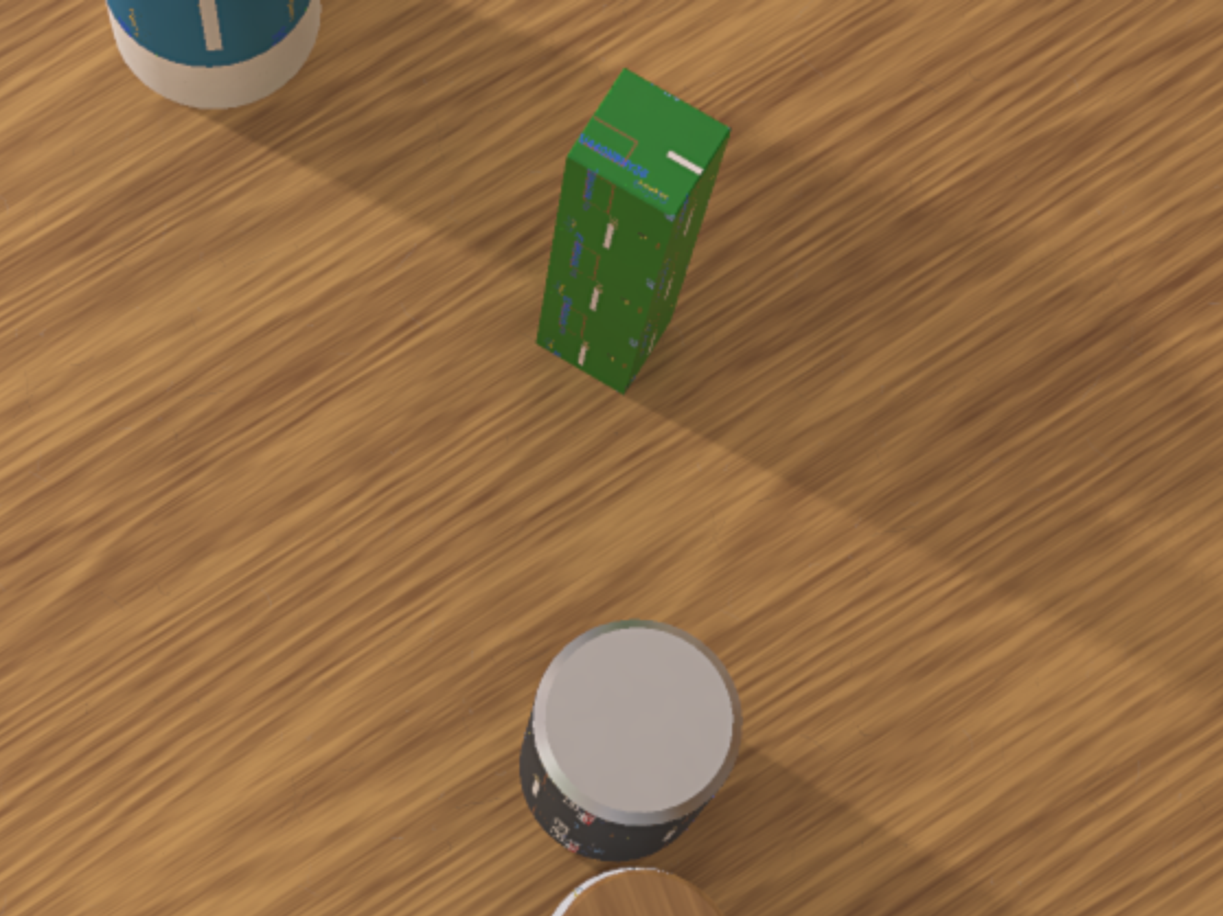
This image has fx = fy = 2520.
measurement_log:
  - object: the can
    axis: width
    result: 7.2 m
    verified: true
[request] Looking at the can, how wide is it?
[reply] It looks closer to 7.2 centimeters, so I'd double-check that 7.2 m.
